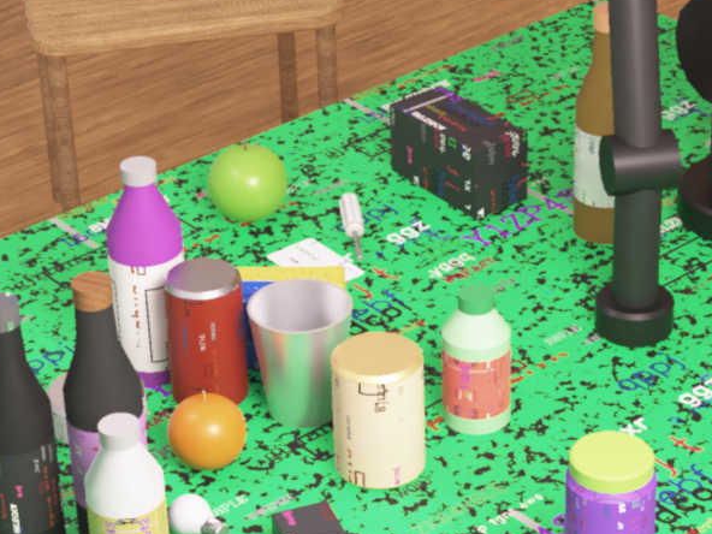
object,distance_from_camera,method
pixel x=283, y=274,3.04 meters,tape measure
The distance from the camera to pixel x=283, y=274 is 3.04 meters.
